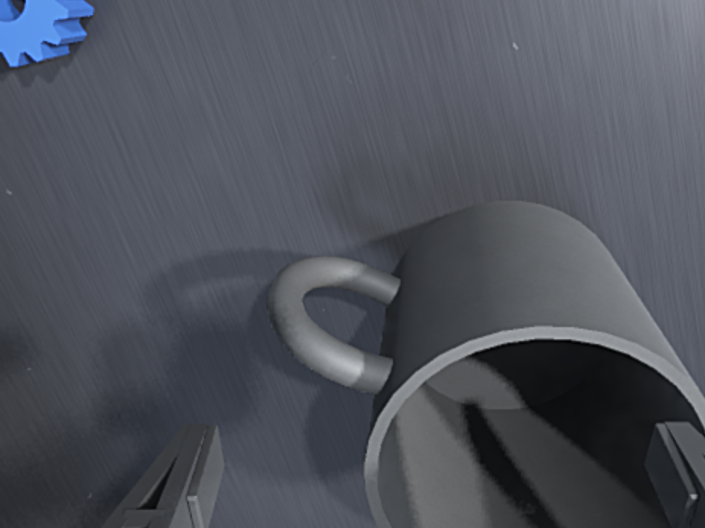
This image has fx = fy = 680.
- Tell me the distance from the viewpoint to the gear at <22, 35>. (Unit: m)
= 0.206
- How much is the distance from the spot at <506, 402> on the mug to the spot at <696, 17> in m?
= 0.145
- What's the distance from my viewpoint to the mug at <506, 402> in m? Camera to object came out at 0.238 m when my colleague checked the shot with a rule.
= 0.238
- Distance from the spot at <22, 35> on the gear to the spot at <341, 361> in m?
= 0.131
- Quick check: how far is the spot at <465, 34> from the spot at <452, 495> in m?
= 0.134
